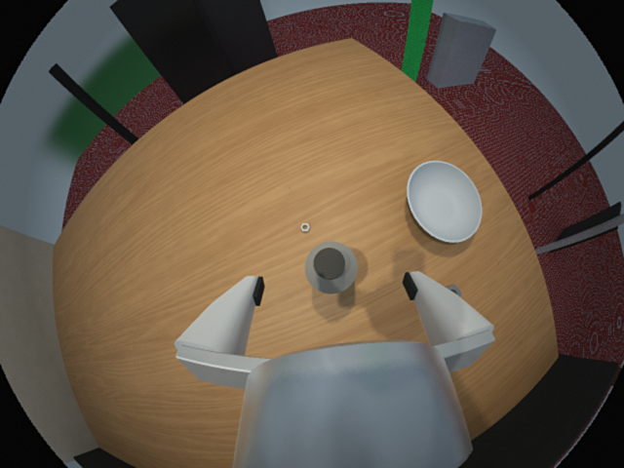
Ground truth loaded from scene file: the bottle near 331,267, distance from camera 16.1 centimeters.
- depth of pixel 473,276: 23 centimeters
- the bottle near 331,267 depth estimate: 16.1 centimeters
